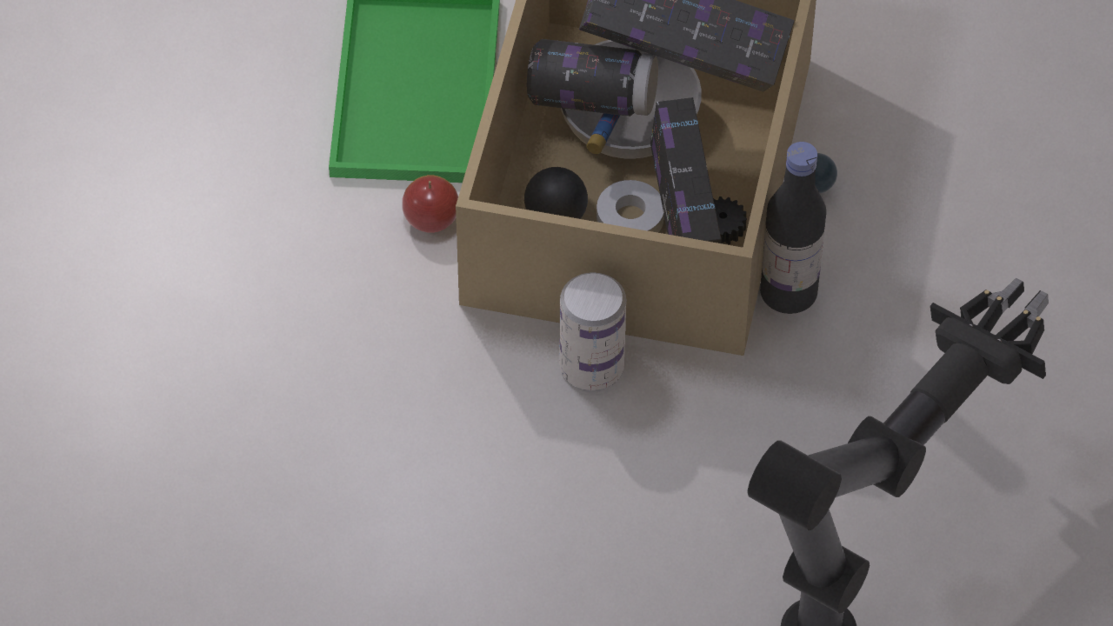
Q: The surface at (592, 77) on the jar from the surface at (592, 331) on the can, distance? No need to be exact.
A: 1 ft
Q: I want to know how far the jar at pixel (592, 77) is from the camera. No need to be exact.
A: 12 ft
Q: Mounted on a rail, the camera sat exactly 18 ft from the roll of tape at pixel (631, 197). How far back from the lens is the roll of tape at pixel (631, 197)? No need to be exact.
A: 18 ft
